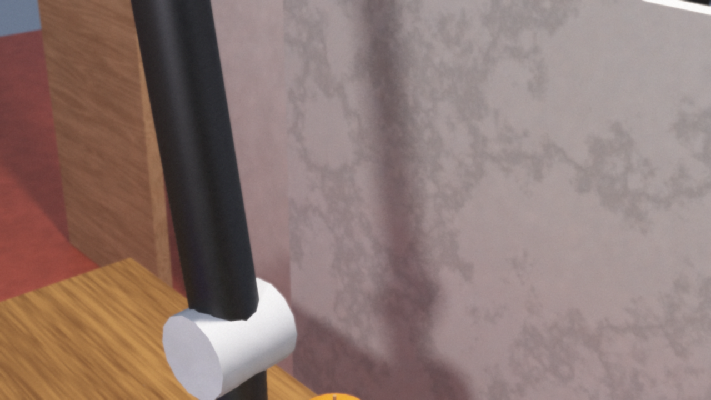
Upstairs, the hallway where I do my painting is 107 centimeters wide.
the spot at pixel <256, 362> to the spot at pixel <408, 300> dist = 50.1 centimeters
